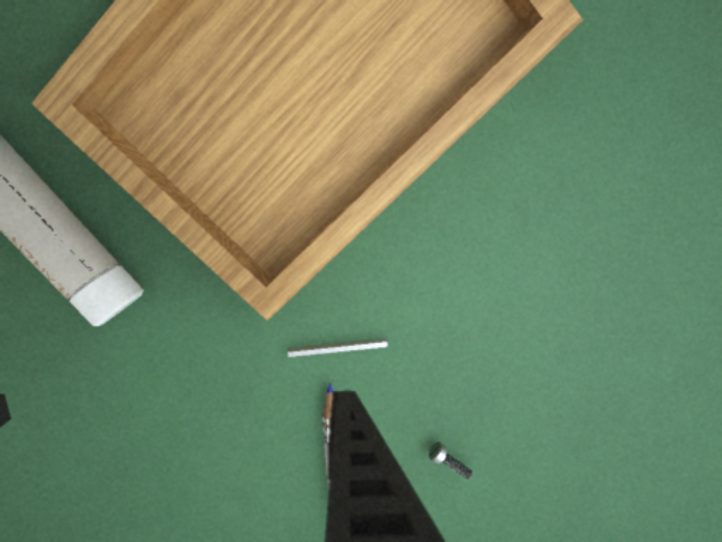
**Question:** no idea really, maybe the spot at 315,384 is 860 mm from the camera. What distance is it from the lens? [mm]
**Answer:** 162 mm

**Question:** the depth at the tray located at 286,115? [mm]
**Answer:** 135 mm

